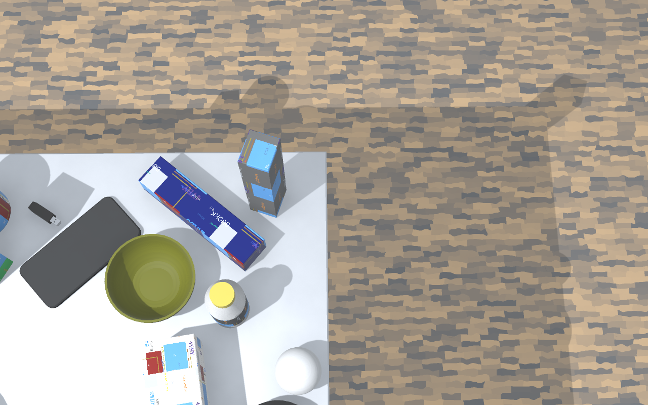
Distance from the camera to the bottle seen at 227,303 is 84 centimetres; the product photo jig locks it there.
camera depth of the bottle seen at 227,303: 84 centimetres
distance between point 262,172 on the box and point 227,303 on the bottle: 14.1 centimetres
